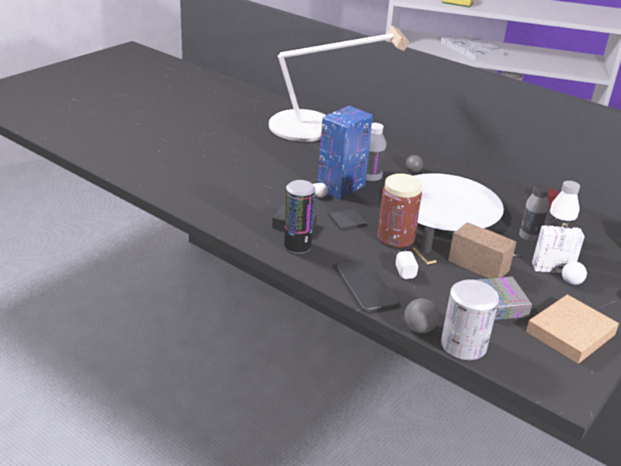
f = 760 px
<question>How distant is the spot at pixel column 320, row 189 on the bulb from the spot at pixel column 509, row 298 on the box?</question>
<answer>48 cm</answer>
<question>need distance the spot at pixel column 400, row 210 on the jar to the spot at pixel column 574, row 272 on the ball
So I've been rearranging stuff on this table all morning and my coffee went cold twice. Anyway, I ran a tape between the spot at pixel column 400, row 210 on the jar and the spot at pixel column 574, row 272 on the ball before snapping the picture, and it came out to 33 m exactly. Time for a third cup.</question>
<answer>That 33 m doesn't fit this picture. I'd estimate 33 cm.</answer>
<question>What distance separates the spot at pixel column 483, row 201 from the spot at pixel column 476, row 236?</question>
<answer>24 cm</answer>
